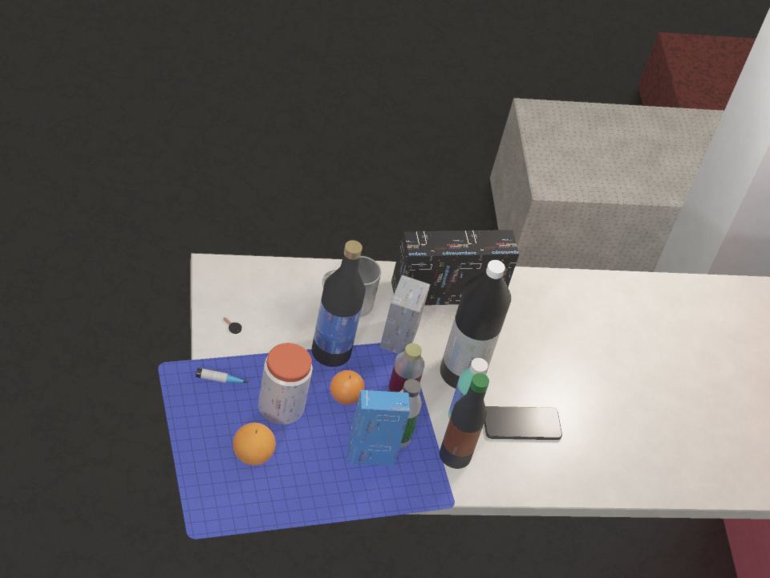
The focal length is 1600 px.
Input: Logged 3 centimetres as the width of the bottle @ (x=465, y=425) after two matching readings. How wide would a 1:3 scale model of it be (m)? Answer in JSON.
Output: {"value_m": 0.01}
